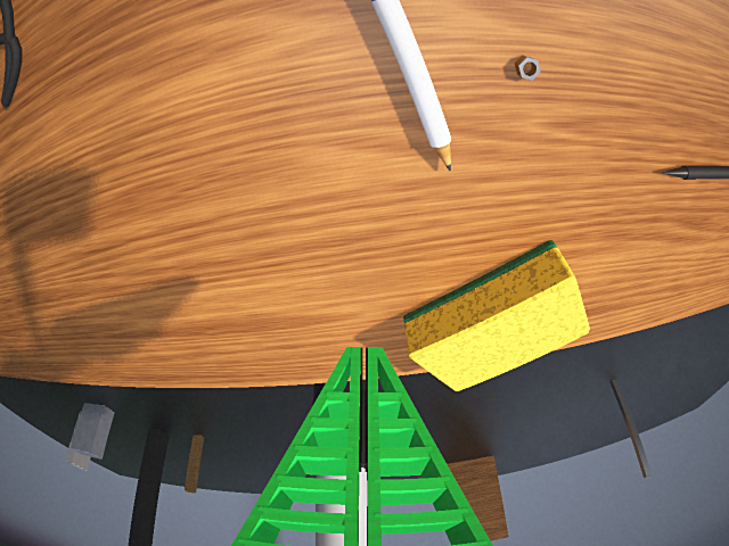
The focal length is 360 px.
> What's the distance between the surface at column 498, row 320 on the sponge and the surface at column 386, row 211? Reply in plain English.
Straight-line distance, the surface at column 498, row 320 on the sponge to the surface at column 386, row 211: 8.9 centimetres.
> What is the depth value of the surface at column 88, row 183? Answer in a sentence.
In camera coordinates, the surface at column 88, row 183 has a depth of 15.3 centimetres.
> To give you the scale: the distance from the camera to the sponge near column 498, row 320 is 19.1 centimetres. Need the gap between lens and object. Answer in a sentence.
The distance from the camera to the sponge near column 498, row 320 is 19.1 centimetres.
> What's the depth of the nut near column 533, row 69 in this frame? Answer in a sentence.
Seen from the camera, the nut near column 533, row 69 lies at a depth of 12.3 centimetres.
